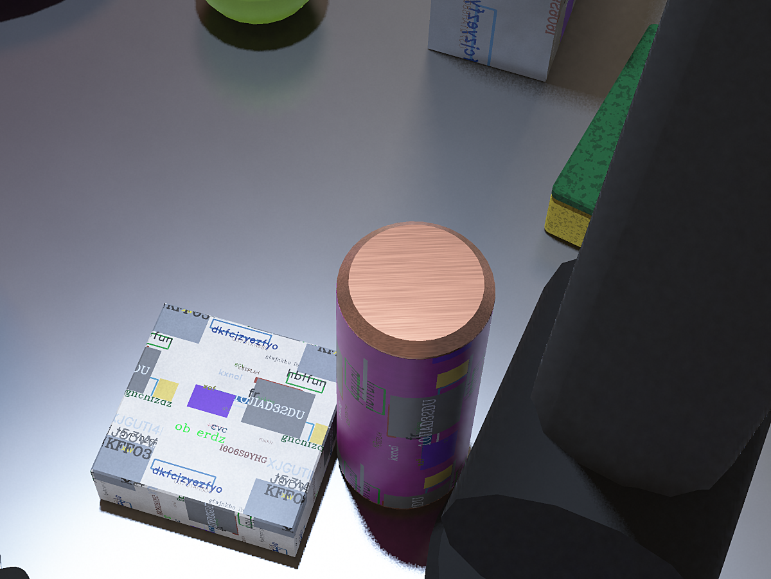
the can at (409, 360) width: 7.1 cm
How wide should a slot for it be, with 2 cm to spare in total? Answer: 9.1 cm
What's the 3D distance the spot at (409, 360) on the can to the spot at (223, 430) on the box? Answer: 17 cm
